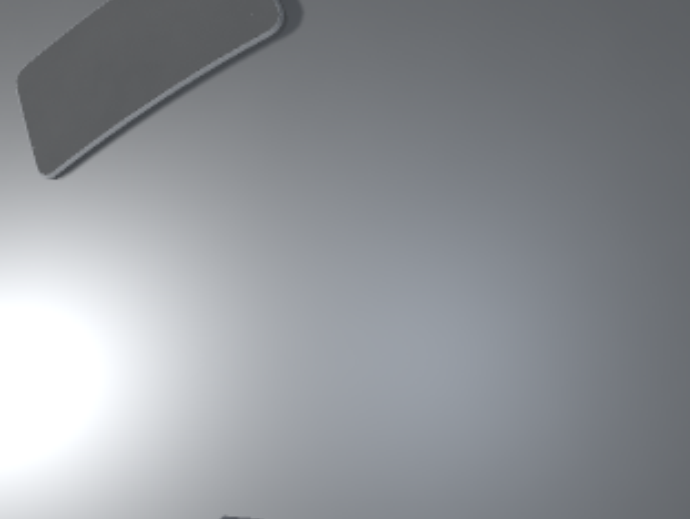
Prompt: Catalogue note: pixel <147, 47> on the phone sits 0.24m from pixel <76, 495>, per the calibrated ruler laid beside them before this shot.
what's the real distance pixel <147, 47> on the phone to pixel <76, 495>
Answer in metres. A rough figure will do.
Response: 0.24m.

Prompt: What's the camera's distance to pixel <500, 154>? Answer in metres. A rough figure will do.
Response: Approximately 0.24m.

